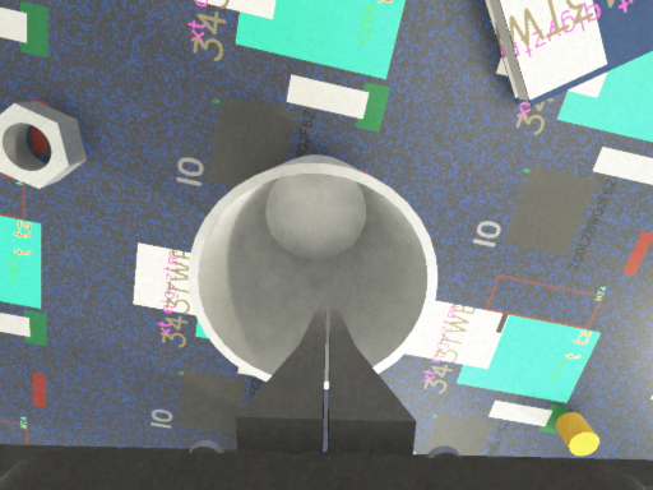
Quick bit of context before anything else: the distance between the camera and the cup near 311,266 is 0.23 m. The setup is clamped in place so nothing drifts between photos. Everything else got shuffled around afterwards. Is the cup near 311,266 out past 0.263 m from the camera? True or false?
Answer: False.
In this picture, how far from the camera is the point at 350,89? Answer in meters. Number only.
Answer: 0.211
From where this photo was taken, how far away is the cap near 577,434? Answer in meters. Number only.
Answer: 0.263
